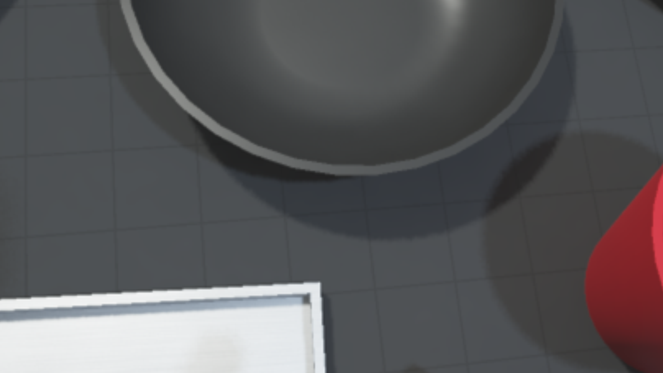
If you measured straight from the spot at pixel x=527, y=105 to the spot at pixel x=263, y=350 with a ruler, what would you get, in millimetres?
135
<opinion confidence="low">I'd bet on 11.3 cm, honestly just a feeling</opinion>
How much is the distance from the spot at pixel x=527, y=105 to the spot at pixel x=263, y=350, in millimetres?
135
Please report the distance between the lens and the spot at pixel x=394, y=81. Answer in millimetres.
275
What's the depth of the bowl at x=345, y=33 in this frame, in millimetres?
280
